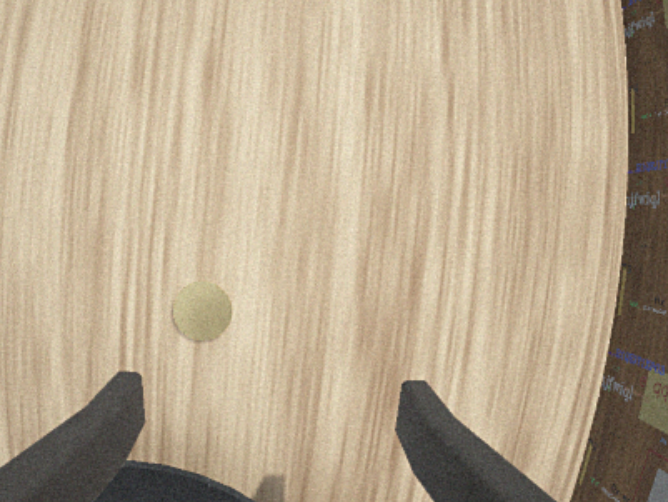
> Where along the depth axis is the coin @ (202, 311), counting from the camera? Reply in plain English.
In camera coordinates, the coin @ (202, 311) has a depth of 8 inches.
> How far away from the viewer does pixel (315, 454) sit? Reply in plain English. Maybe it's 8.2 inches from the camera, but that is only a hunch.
Along the camera's viewing axis, pixel (315, 454) is 8.5 inches out.
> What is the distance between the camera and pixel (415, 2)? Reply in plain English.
In camera coordinates, pixel (415, 2) has a depth of 8.4 inches.
